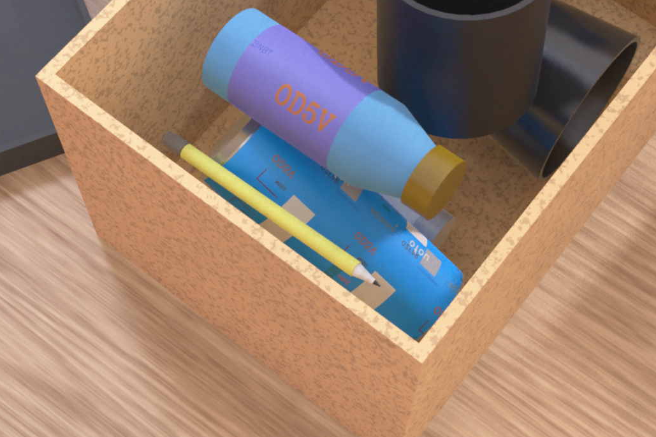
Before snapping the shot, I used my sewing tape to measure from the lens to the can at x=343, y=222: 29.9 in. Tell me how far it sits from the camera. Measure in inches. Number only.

29.9

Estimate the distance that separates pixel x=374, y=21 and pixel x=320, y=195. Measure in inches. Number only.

8.8

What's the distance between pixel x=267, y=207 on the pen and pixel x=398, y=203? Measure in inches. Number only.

4.8

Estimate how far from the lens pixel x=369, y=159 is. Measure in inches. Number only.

27.2

